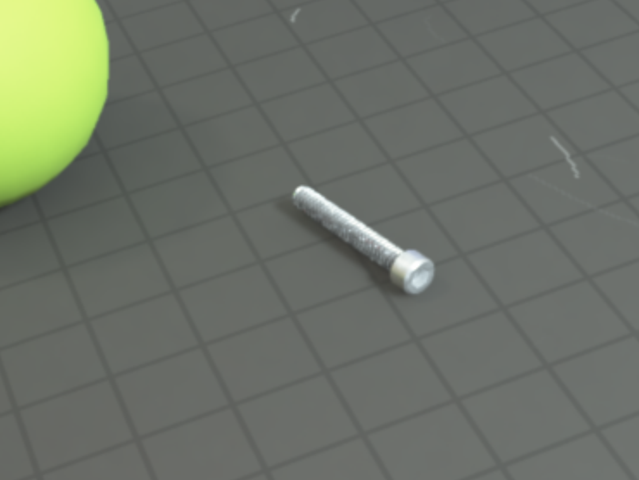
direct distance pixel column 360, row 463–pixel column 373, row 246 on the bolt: 5 centimetres
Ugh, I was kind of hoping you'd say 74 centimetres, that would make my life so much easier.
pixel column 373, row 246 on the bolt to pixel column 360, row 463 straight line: 5 centimetres
